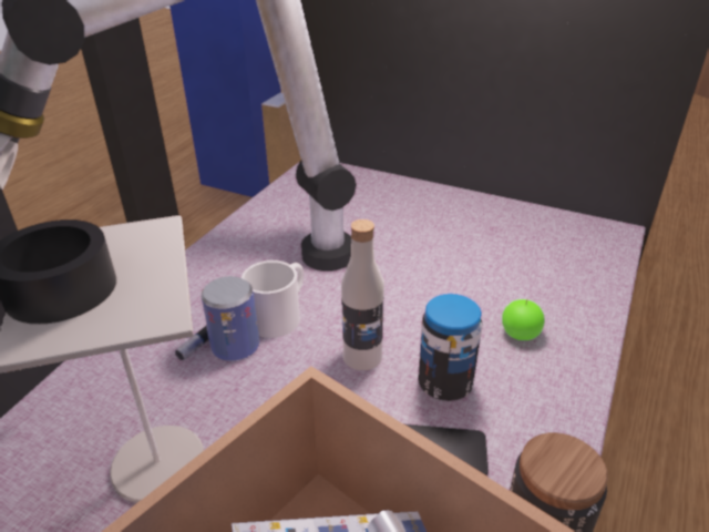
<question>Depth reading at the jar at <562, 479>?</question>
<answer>The jar at <562, 479> has a depth from the camera of 562 mm.</answer>
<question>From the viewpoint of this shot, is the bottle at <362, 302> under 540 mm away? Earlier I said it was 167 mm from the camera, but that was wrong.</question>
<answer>No.</answer>
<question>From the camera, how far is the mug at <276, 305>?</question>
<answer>The camera is separated from the mug at <276, 305> by 913 mm.</answer>
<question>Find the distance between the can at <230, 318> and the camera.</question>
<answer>The camera sees the can at <230, 318> at a depth of 854 mm.</answer>
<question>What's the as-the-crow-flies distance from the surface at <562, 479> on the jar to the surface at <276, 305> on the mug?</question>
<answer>The straight-line distance between the surface at <562, 479> on the jar and the surface at <276, 305> on the mug is 489 mm.</answer>
